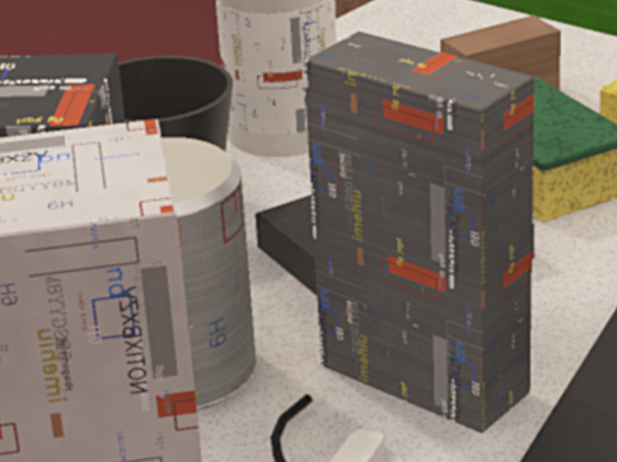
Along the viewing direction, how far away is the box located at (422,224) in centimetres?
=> 72.2 centimeters
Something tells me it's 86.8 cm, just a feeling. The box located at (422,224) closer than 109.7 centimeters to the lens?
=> yep
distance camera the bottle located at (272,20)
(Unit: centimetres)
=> 95.7 centimeters
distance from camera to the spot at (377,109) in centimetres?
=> 71.1 centimeters
